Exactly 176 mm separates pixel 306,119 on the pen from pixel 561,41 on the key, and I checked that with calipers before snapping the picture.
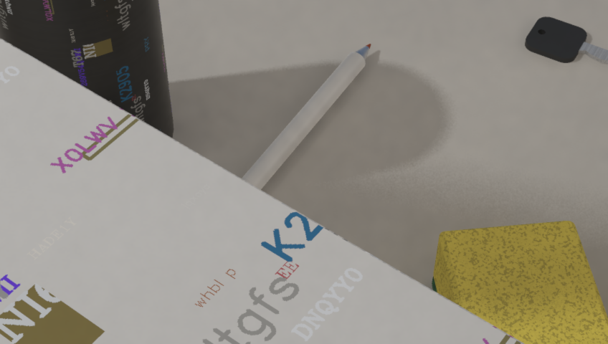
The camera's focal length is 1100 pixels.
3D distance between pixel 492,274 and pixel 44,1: 242 mm
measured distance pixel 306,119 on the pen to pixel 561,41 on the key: 176 mm
